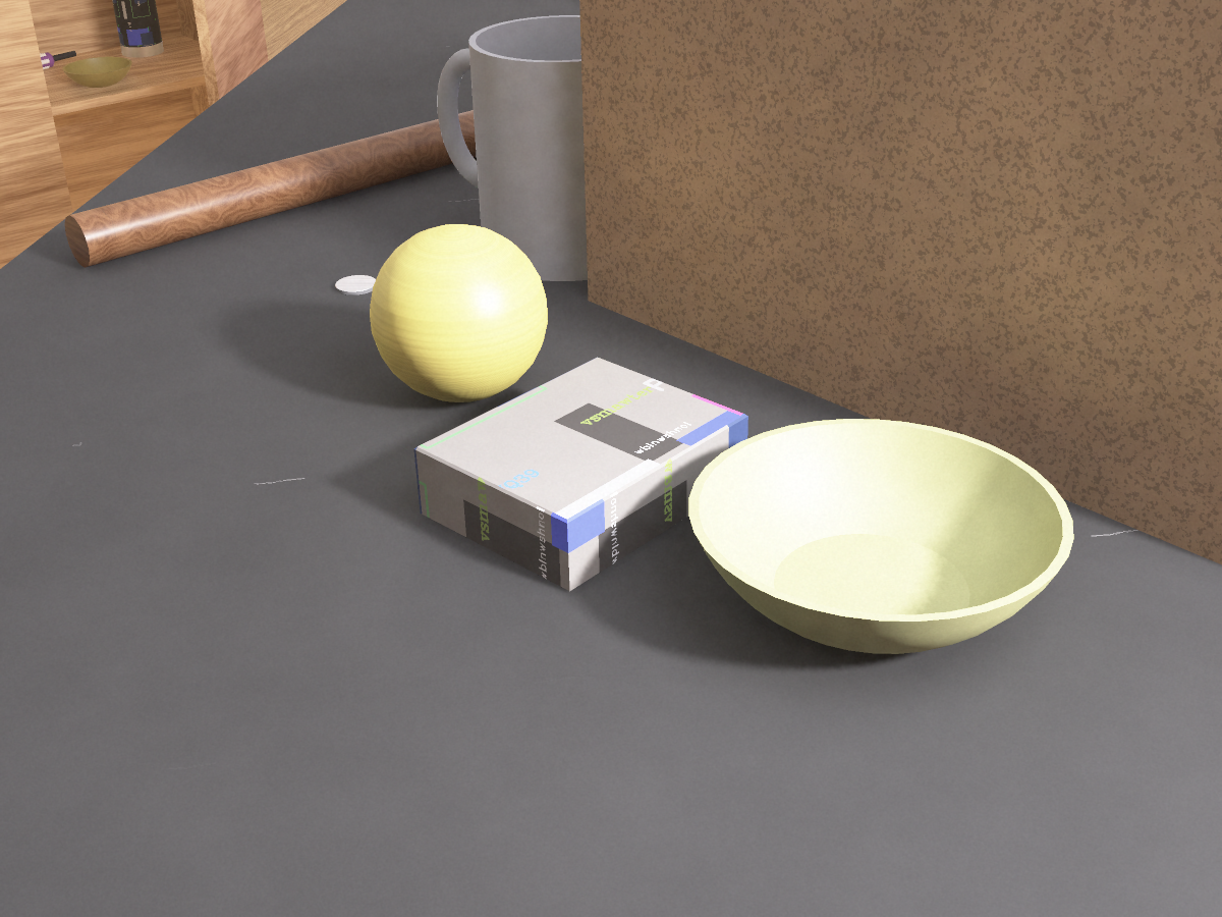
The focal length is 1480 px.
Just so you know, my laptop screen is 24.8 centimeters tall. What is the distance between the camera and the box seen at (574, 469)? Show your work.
Real size ≈ 9.9 cm
Edge pixels: (462, 534), (720, 405)
Apparent size = √((720 - 462)² + (534 - 405)²) = 288 px
Distance from the camera = focal length × real size / apparent size = 1480 × 9.9 / 288 = 50.9 cm
